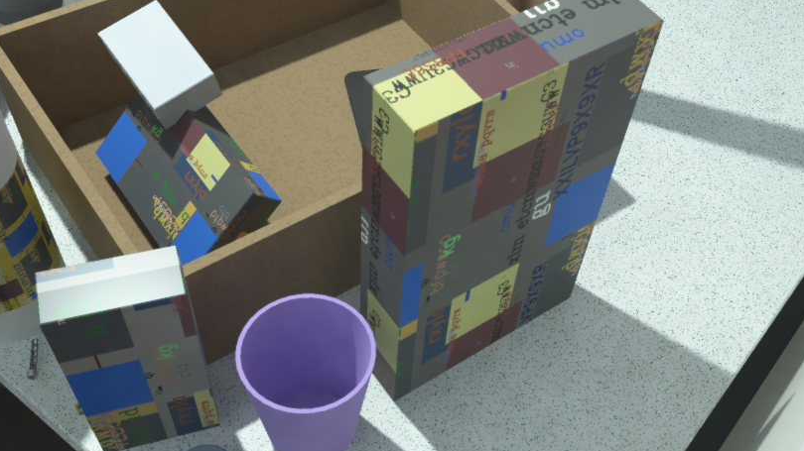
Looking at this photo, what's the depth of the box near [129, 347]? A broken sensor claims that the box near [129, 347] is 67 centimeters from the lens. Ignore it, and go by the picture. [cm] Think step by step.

True span: about 8.3 cm
Edge pixels: (60, 366), (197, 331)
Span in the image = sqrt((197 - 60)^2 + (366 - 331)^2) = 141 px
Focal length: about 920 px
Distance from the camera = focal length * true span / span in the image = 920 * 8.3 / 141 = 54.2 cm
